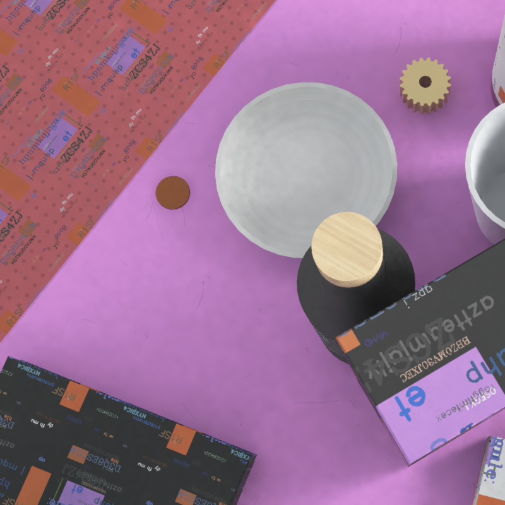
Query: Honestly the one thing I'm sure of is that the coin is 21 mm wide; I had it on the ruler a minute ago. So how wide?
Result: Based on your figure, 21 mm.
